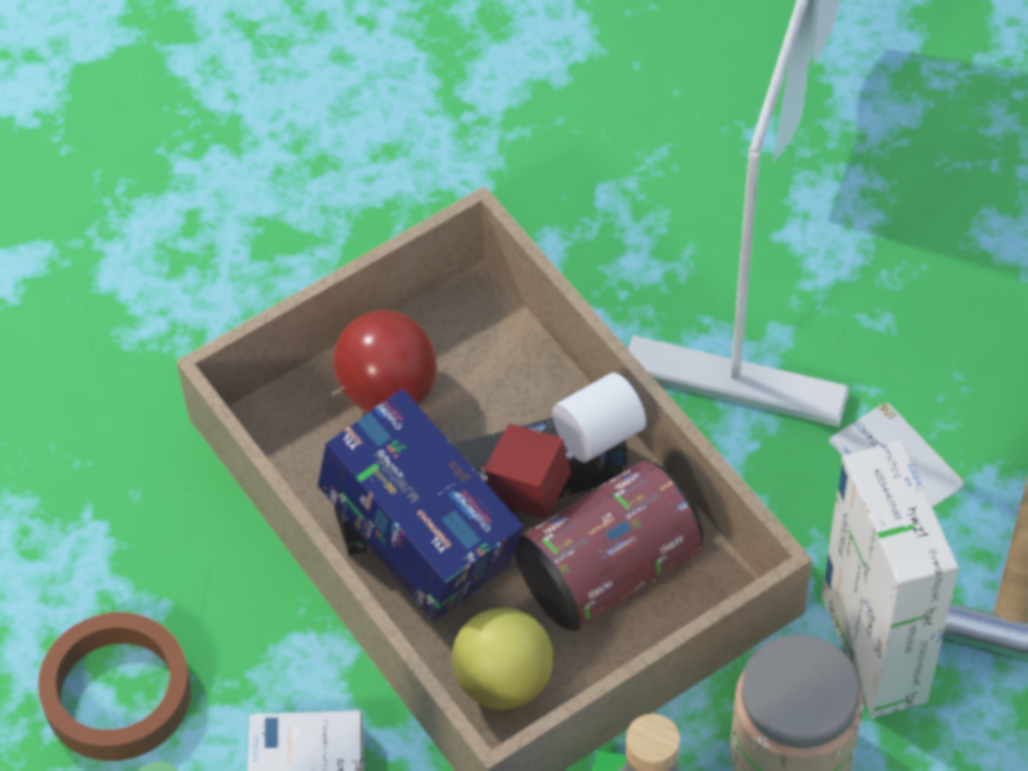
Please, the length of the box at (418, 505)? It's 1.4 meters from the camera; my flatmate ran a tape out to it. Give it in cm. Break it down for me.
Distance from the camera ≈ 140.0 cm, as given
Edges: (352, 426), (486, 582)
Apparent size = sqrt((486 - 352)^2 + (582 - 426)^2) = 206 px
Focal length ≈ 2760 px
Real size = distance from the camera * apparent size / focal length = 140.0 * 206 / 2760 = 10.4 cm
